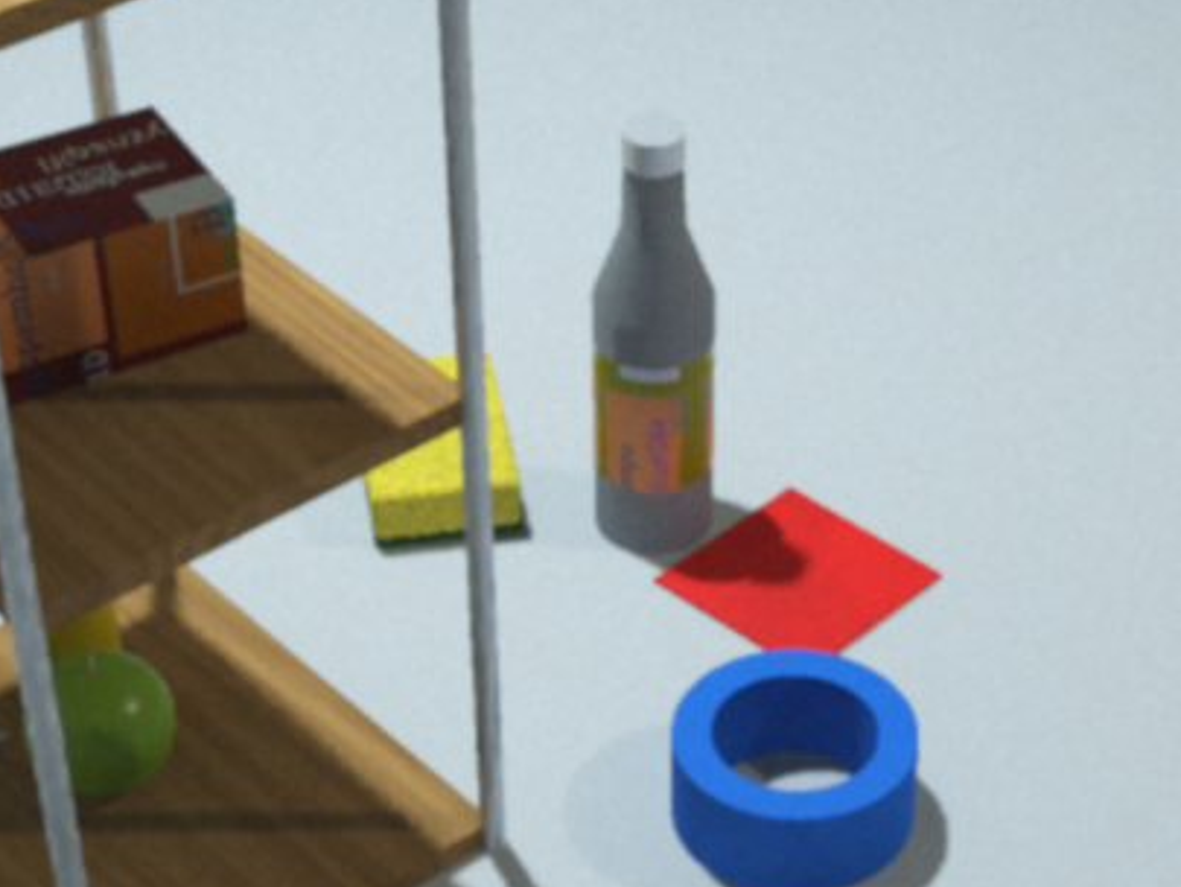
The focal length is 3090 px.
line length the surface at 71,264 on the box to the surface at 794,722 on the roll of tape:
41 cm.
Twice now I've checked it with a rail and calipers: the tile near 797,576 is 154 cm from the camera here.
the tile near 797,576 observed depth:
154 cm.
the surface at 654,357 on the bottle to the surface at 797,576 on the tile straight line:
14 cm.
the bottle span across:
6 cm.
